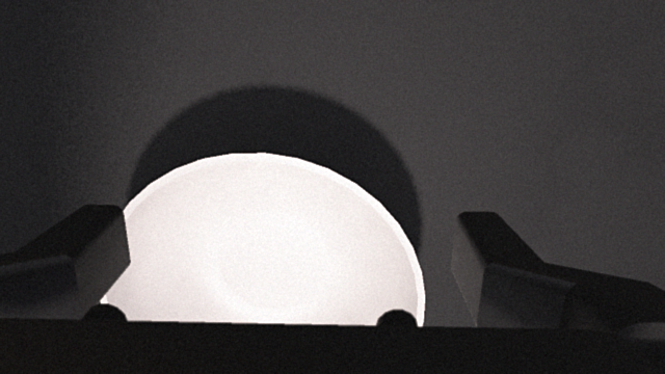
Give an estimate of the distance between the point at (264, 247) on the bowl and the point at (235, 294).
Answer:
Approx. 3.2 cm.
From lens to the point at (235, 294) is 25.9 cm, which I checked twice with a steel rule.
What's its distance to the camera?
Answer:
25.9 cm.
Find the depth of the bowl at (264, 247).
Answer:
Approx. 24.9 cm.
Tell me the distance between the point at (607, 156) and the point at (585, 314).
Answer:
Approx. 18.7 cm.
